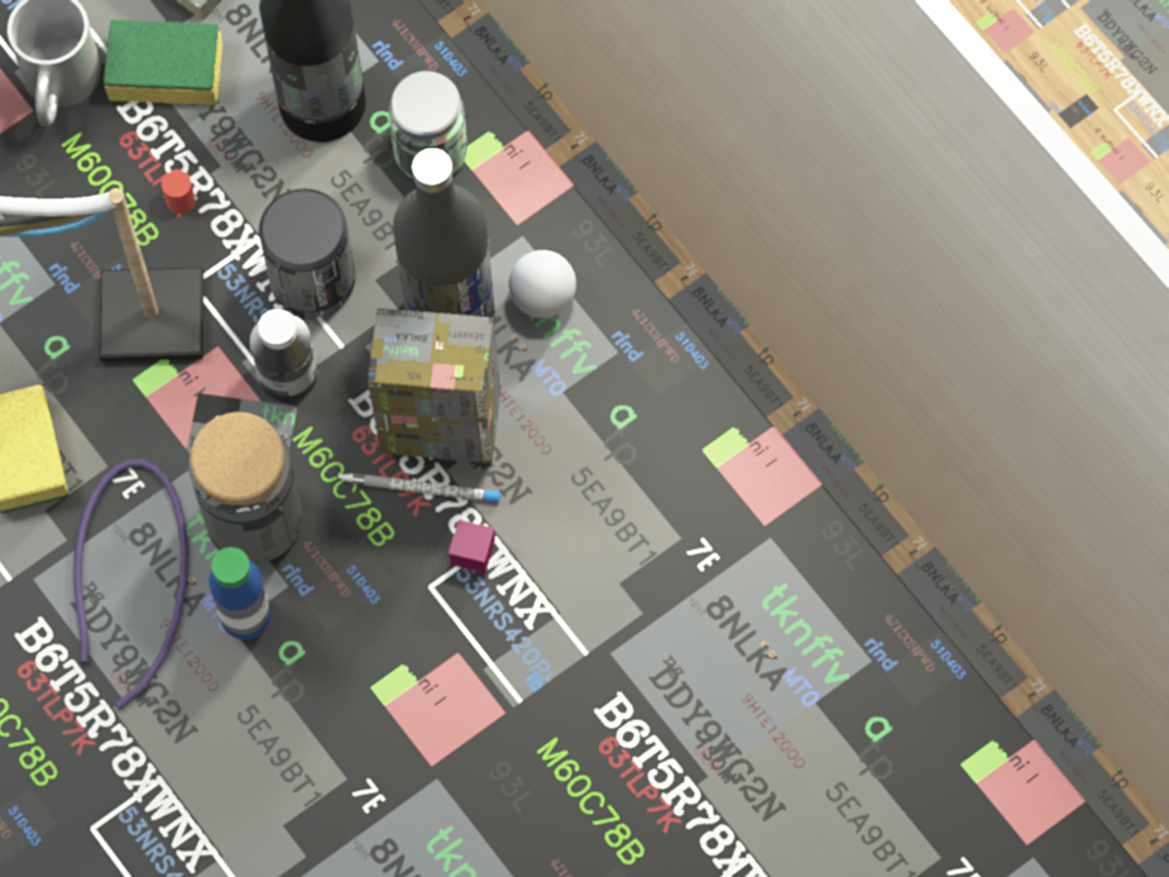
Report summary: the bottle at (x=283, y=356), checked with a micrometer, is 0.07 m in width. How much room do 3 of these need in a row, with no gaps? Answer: 0.21 m
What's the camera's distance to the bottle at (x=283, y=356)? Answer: 4.82 m
